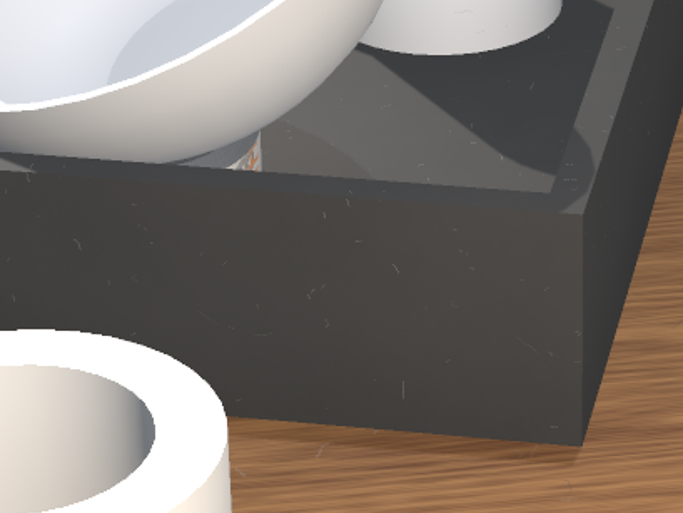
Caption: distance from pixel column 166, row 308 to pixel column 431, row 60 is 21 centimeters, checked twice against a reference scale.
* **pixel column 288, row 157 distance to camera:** 106.2 centimeters
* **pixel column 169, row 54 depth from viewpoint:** 102 centimeters
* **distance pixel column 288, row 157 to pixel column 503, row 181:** 6.4 centimeters
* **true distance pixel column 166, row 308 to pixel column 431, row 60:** 21 centimeters
